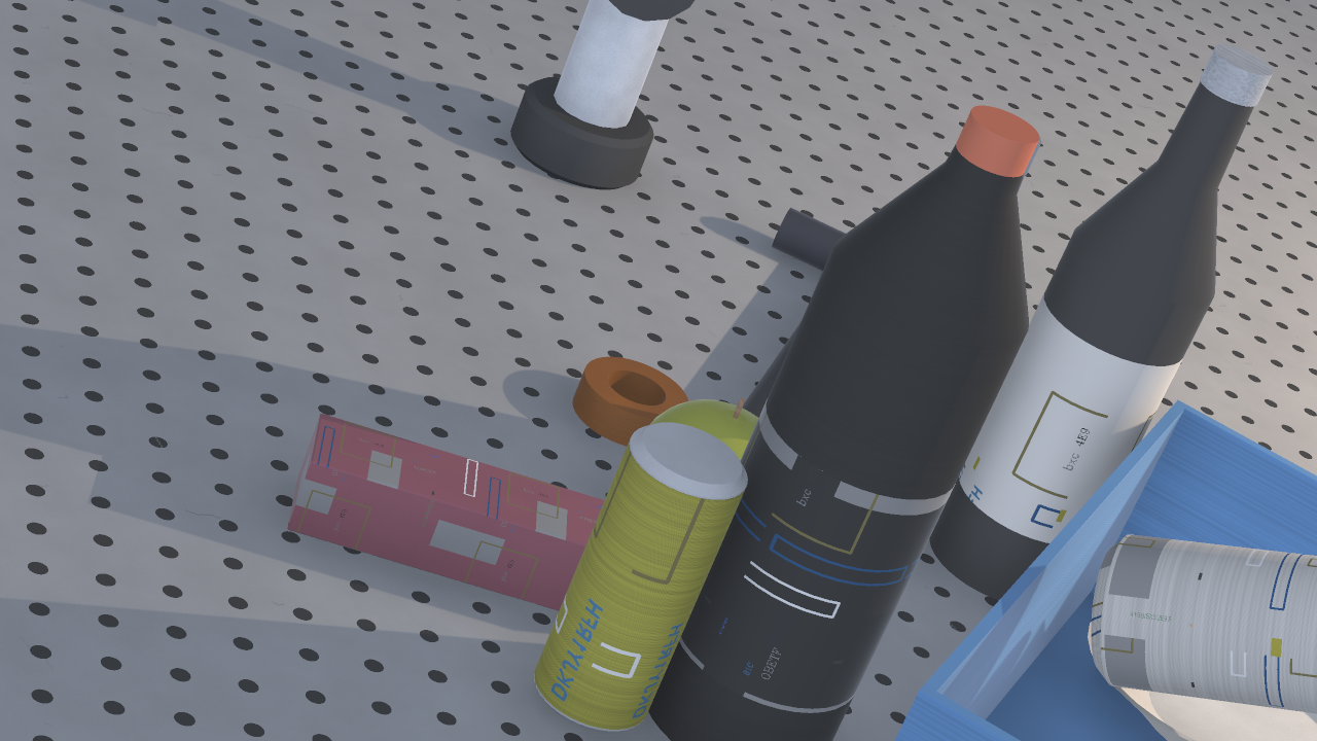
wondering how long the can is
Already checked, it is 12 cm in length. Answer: 12 cm
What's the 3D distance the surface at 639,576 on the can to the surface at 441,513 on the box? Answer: 11 cm
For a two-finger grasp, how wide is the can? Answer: 4 cm
